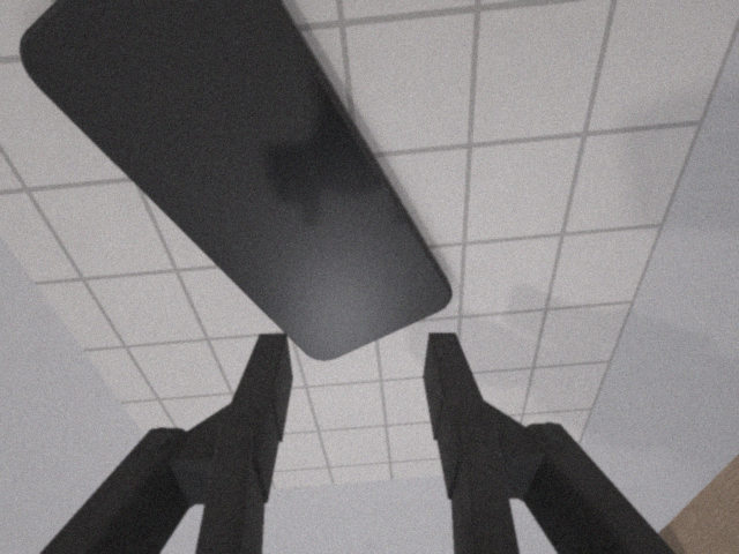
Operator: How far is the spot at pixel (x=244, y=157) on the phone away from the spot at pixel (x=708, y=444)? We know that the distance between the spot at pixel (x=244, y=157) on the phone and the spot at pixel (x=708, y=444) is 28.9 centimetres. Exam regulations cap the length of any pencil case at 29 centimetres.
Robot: 28.9 centimetres
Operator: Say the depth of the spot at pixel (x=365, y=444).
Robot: about 21.6 centimetres
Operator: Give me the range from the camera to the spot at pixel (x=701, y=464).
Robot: about 23.9 centimetres
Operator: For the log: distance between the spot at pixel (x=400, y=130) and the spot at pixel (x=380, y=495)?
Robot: about 22.4 centimetres
